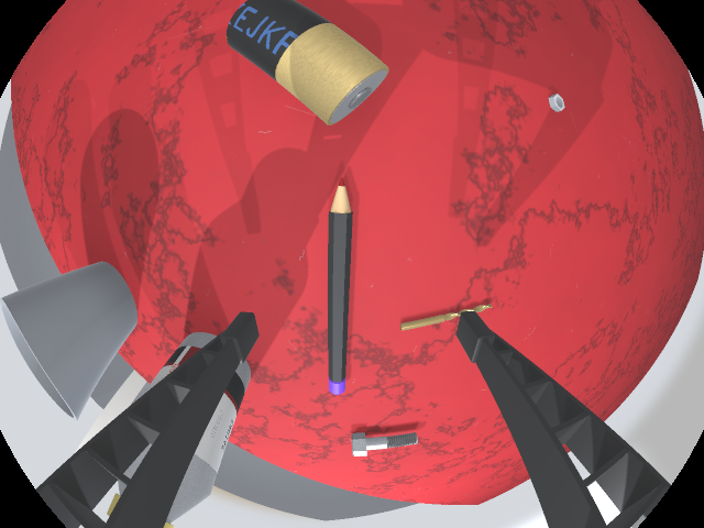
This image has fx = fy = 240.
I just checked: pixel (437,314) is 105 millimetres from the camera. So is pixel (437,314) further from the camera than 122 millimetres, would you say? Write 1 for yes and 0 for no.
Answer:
0
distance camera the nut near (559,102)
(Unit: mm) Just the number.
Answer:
67
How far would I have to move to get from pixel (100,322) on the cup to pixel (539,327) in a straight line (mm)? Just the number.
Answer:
240
